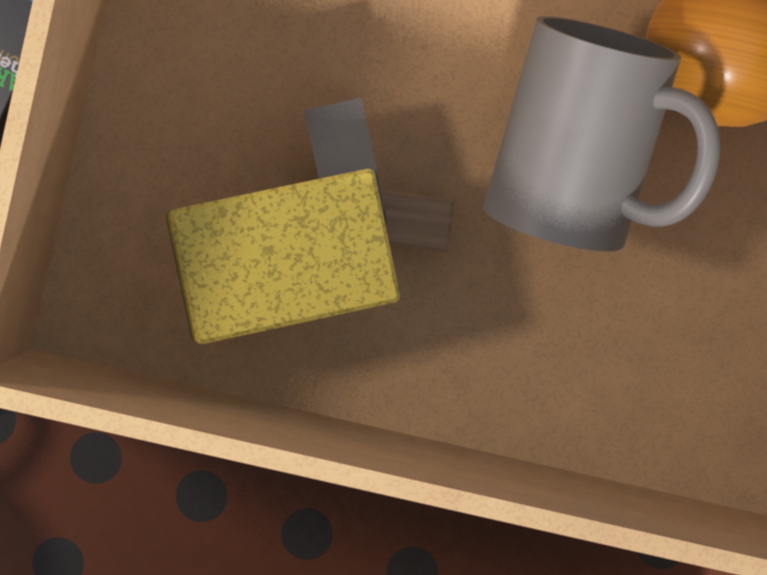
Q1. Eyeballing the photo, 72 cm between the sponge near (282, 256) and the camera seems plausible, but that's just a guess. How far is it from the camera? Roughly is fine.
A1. 100 cm

